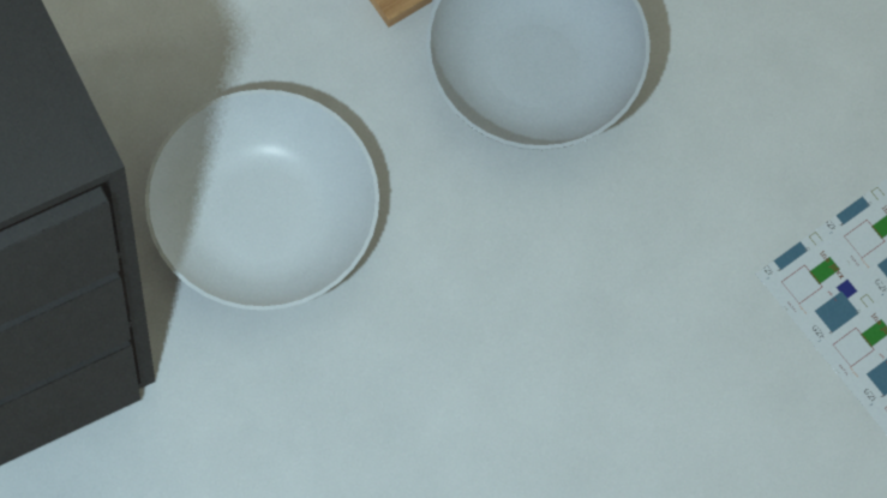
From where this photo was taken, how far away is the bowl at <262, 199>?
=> I'd say 2.65 m.
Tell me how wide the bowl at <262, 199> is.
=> 0.17 m, roughly.
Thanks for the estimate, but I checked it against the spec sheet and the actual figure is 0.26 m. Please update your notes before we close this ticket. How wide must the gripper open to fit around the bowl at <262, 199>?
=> 0.26 m wide.
